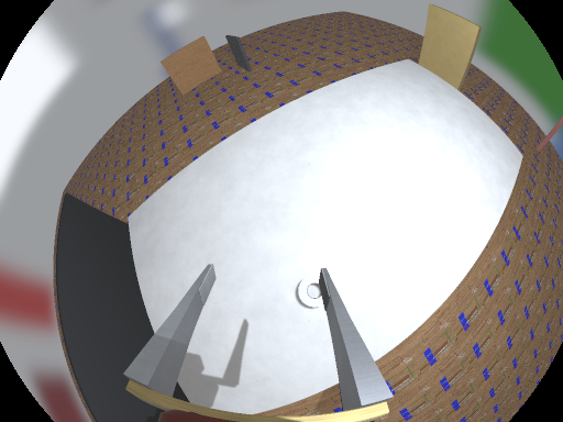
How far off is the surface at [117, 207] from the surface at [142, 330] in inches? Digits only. 76.3
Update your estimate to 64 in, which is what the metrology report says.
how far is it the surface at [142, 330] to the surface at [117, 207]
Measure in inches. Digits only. 64
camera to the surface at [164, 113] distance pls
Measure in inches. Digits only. 69.6
